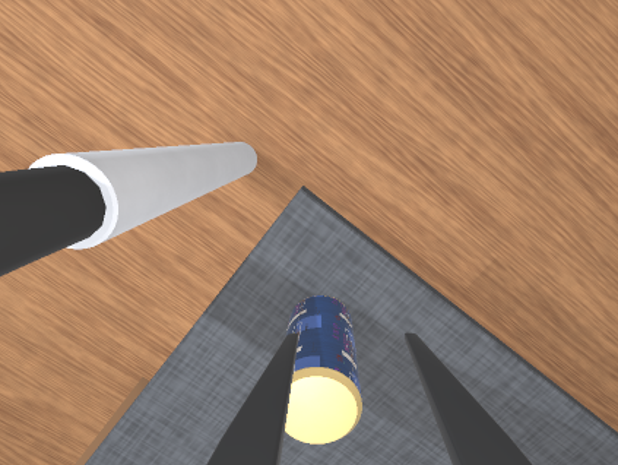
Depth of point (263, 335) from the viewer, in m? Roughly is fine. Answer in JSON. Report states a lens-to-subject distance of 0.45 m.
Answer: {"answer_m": 0.45}
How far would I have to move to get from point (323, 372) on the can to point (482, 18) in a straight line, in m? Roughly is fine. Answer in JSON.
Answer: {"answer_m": 1.13}
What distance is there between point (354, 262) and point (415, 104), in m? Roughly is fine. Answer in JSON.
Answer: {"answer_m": 0.82}
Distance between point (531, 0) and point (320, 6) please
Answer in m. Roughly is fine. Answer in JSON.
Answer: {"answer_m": 0.61}
